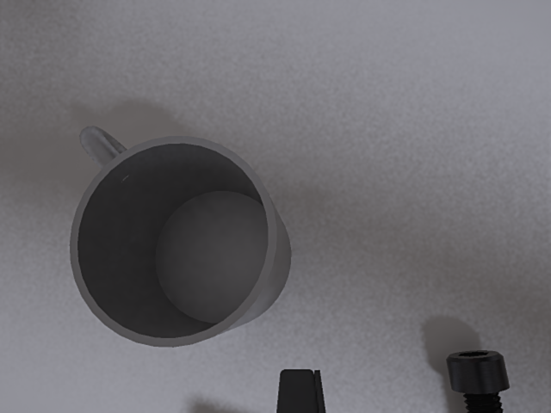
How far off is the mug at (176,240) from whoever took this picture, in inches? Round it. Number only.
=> 9
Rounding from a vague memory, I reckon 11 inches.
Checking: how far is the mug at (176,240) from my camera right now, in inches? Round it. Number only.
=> 9
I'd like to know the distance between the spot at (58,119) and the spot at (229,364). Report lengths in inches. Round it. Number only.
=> 7
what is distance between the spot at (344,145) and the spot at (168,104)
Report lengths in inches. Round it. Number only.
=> 4
